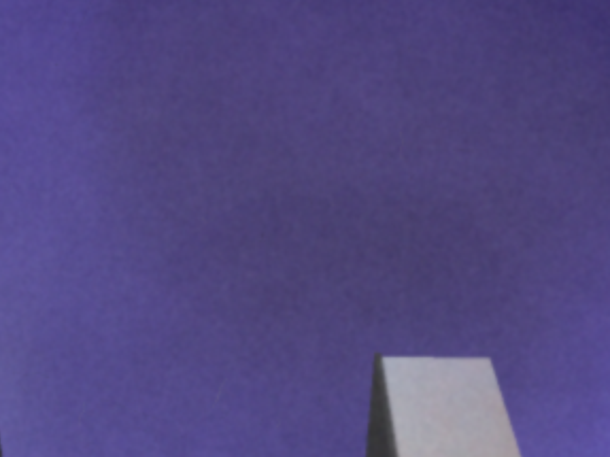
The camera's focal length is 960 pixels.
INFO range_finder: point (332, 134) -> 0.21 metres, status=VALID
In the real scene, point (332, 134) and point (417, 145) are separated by 0.02 metres, point to point.
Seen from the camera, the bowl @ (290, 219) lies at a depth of 0.21 metres.
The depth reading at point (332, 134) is 0.21 metres.
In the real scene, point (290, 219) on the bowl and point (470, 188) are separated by 0.04 metres, point to point.
